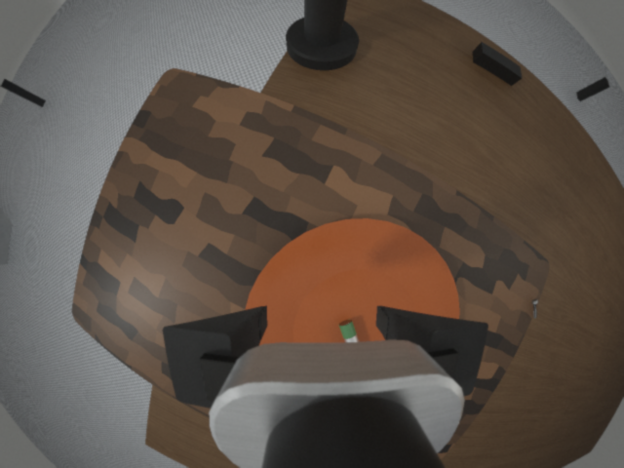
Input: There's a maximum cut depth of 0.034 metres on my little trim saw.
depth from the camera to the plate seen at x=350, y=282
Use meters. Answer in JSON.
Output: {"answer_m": 0.251}
